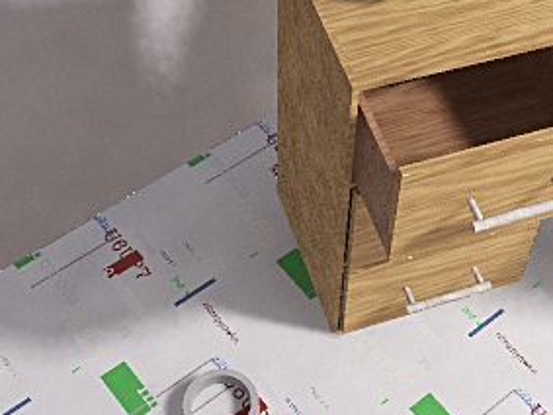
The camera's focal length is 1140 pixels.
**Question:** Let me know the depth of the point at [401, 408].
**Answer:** 1478 mm

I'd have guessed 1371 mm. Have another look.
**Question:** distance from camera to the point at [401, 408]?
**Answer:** 1478 mm

